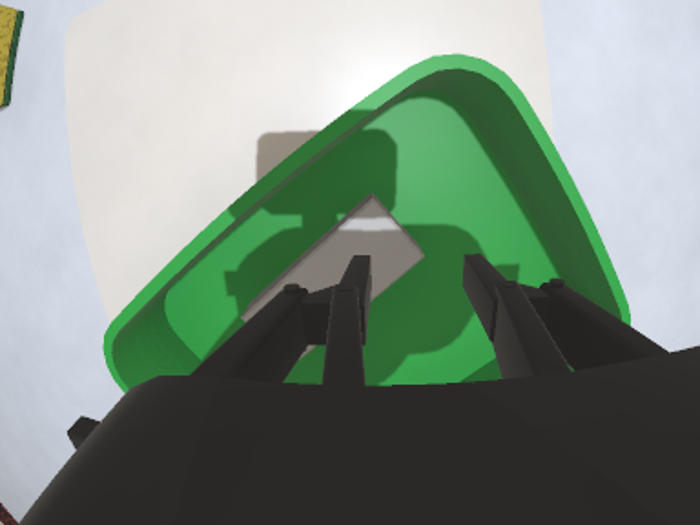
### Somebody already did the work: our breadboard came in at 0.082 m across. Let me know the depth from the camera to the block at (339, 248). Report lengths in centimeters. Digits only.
15.7

